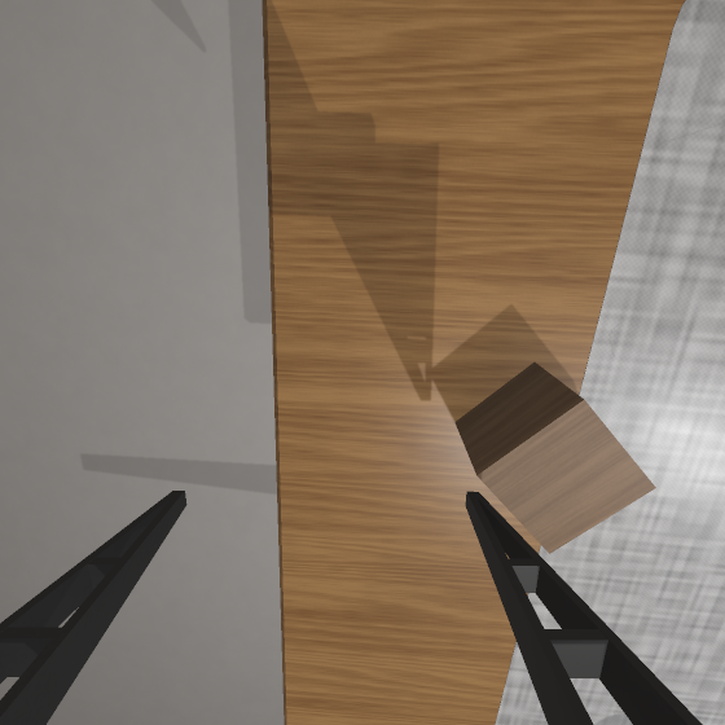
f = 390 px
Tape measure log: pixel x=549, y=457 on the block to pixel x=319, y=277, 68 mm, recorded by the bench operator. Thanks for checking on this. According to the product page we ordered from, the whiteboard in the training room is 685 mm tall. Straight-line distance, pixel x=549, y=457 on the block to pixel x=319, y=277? 68 mm
